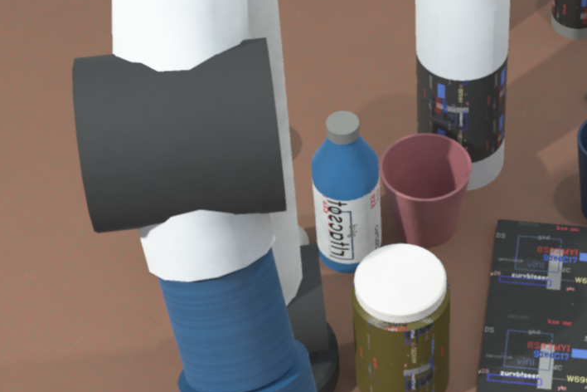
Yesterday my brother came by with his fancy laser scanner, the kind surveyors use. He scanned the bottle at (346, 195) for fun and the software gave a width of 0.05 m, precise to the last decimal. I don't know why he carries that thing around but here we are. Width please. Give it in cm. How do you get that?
Actual span ≈ 5.0 cm (given)
No estimate is needed, so the answer is 5.0 cm.
